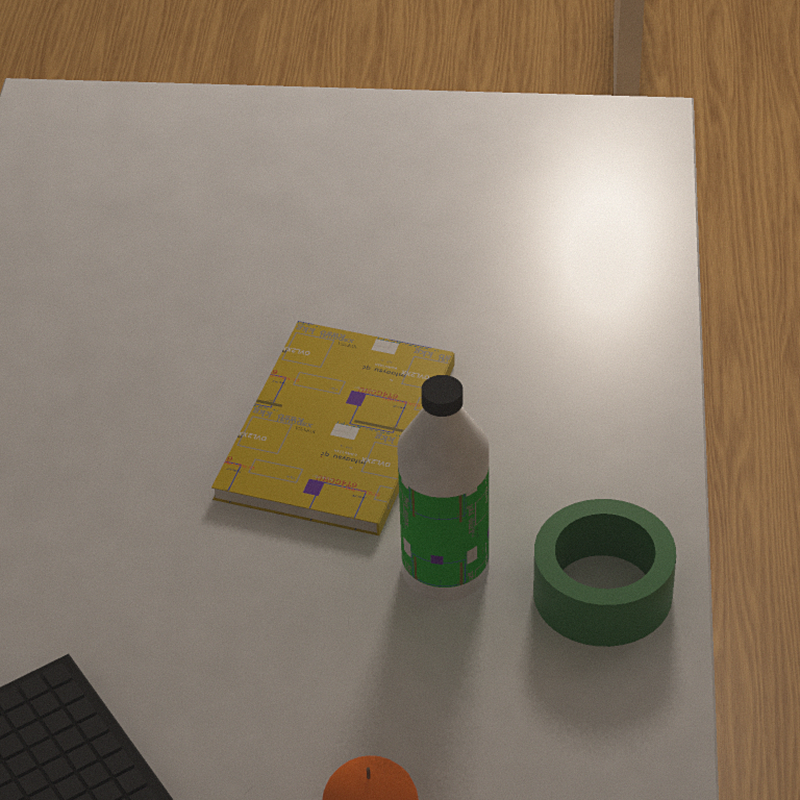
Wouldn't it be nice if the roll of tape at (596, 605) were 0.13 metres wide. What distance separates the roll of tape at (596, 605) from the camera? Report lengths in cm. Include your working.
Actual size ≈ 10.5 cm
Endpoints: (533, 572), (674, 572)
Size in pixels = 674 - 533 = 141 px
Focal length ≈ 2270 px
Distance = focal length × actual size / size in pixels = 2270 × 10.5 / 141 = 169.0 cm
